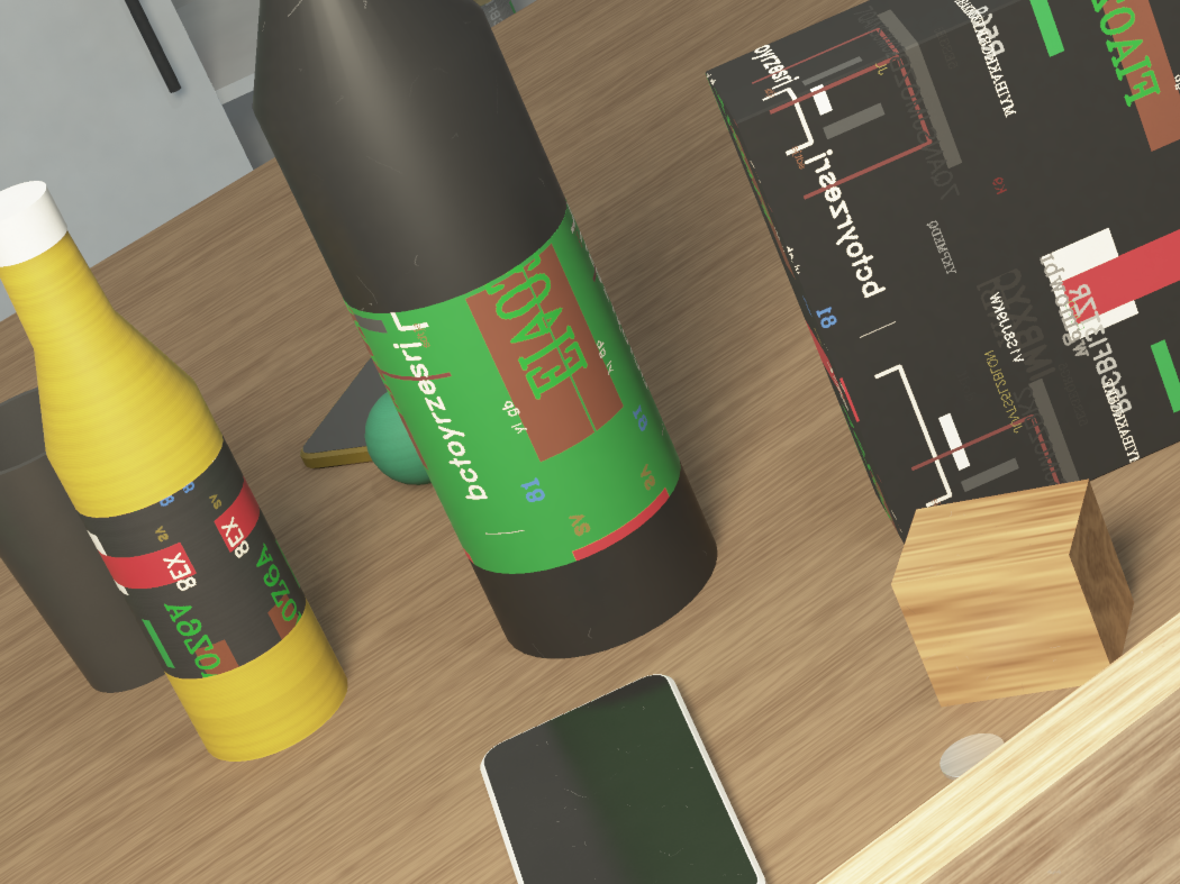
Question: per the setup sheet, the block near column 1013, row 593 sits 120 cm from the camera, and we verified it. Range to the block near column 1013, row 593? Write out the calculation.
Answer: Distance from the camera ~ 120.0 cm (as stated)
Answer: 120.0 cm
